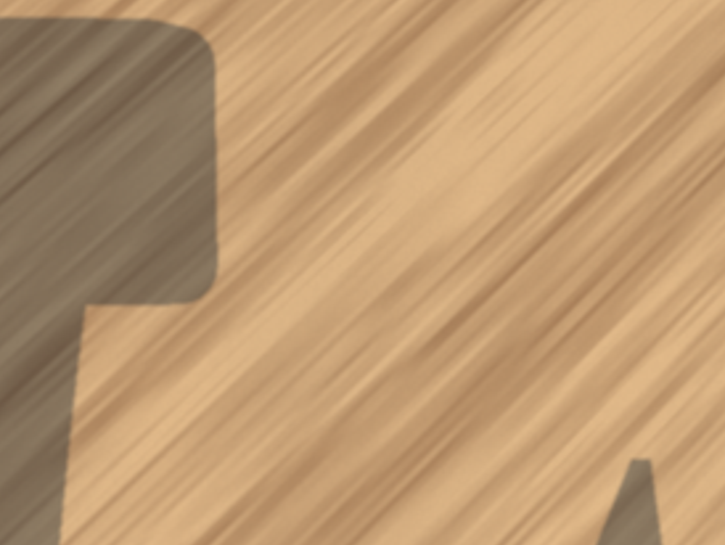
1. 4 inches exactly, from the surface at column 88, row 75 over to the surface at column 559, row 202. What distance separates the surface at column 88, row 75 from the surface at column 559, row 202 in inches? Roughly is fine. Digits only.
4
